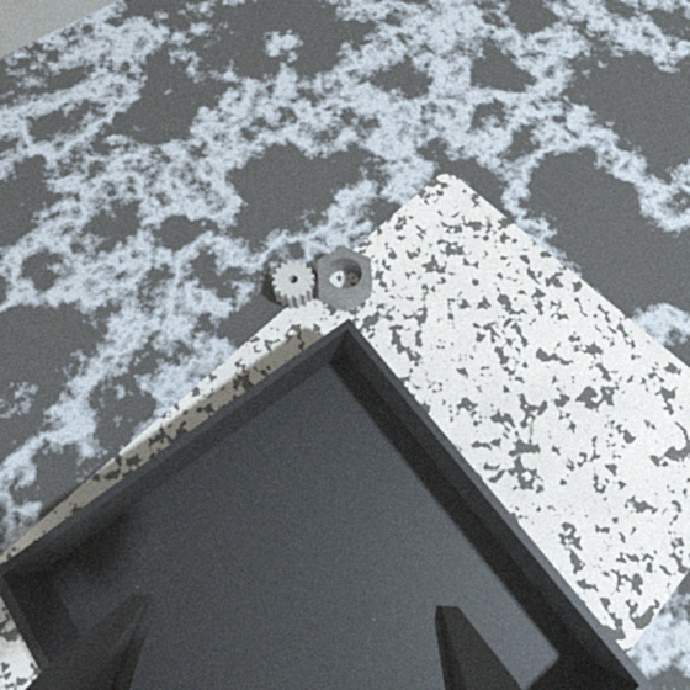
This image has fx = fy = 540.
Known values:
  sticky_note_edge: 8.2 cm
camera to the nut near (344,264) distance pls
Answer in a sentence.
In camera coordinates, the nut near (344,264) has a depth of 40.1 cm.
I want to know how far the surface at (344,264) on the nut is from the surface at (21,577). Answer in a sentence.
Measured in 3D, the distance from the surface at (344,264) on the nut to the surface at (21,577) is 28.1 cm.
